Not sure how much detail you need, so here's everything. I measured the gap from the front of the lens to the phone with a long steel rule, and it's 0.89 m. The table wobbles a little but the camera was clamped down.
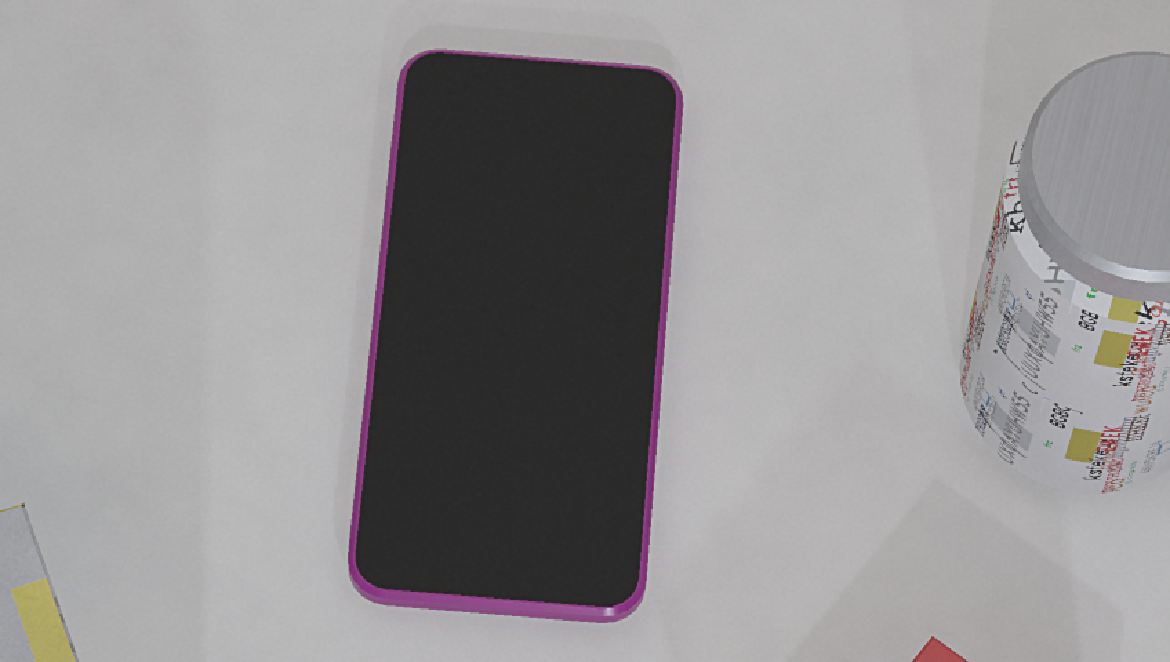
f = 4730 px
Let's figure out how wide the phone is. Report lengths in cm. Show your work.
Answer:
Distance = 89.0 cm (from the question)
Opposite edges: (373, 324), (663, 347)
Apparent size = √((663 - 373)² + (347 - 324)²) = 291 px
Actual size = distance × apparent size / focal length = 89.0 × 291 / 4730 = 5.5 cm
